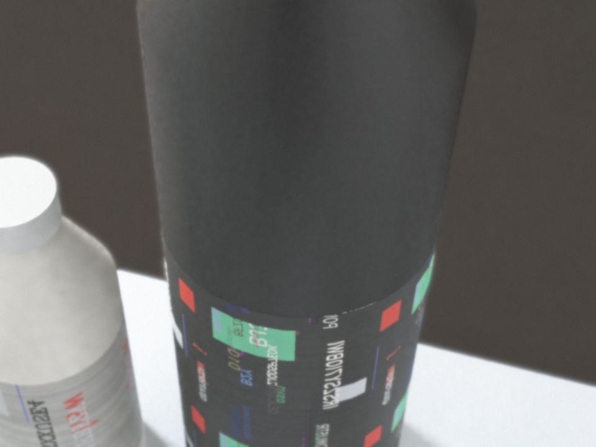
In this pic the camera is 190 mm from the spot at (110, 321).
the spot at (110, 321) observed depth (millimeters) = 190
